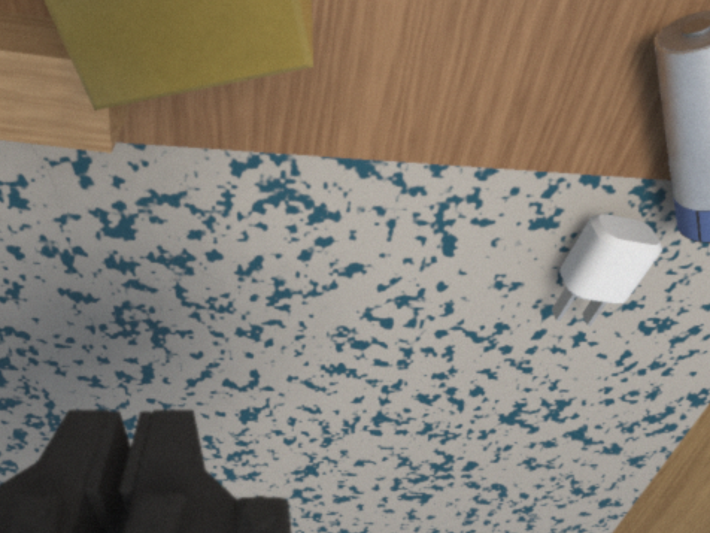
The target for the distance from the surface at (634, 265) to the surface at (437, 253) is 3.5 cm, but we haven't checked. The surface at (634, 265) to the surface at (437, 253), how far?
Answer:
6.6 cm.
